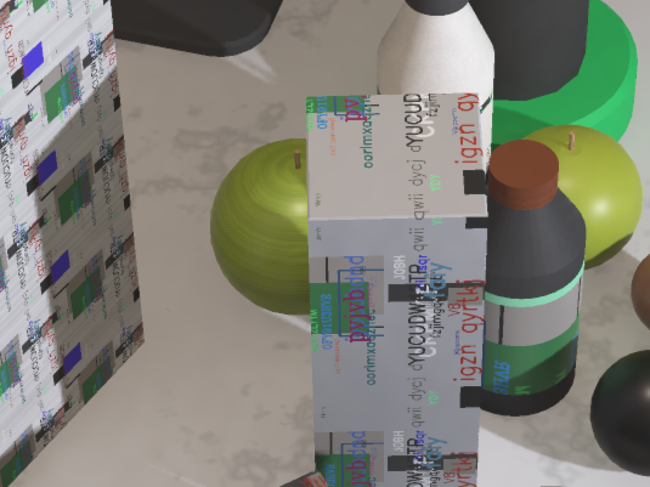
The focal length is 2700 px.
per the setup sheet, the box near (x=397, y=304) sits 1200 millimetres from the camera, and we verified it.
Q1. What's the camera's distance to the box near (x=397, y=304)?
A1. 1200 millimetres.

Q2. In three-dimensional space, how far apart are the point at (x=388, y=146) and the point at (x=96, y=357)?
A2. 250 millimetres.

